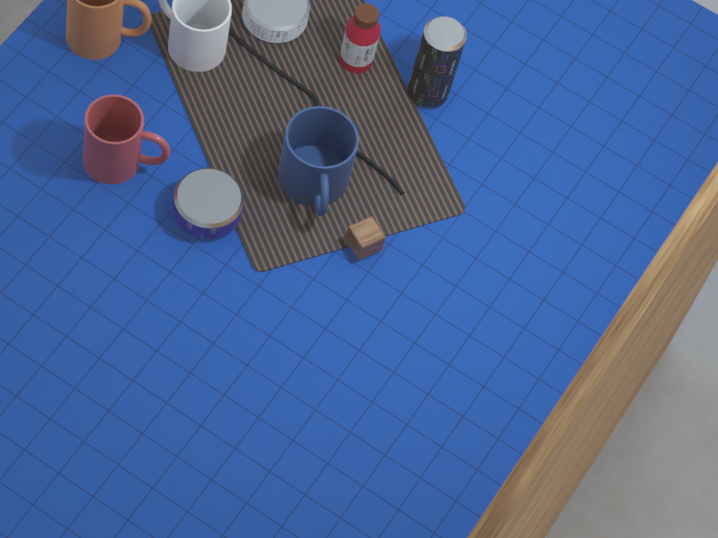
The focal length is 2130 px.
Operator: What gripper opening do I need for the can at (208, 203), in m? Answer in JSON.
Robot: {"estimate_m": 0.08}
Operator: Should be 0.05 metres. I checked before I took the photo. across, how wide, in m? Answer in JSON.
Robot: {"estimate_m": 0.05}
